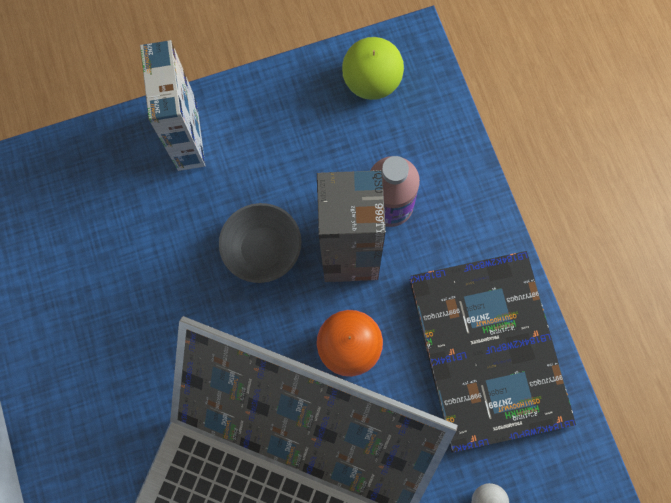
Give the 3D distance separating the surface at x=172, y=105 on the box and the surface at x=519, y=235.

Around 46.1cm

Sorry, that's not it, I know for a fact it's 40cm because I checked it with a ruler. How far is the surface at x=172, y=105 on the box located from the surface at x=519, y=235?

40cm

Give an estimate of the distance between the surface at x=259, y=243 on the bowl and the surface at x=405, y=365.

Around 20.8cm

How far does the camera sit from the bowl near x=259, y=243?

Around 91.8cm

